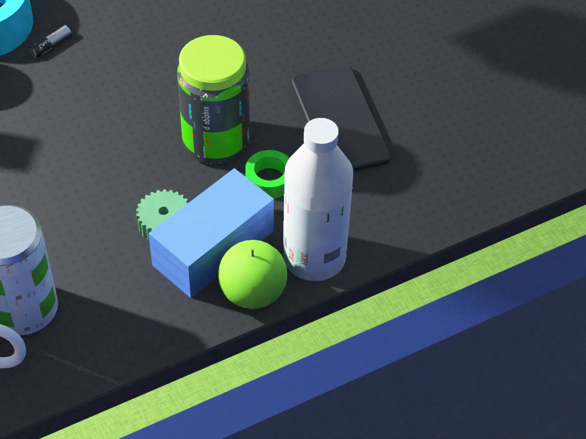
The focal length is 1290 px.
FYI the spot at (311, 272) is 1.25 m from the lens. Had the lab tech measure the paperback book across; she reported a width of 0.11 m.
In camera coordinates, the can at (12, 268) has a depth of 1.129 m.
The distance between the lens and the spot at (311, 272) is 1.25 m.
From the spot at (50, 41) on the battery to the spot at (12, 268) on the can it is 0.39 m.
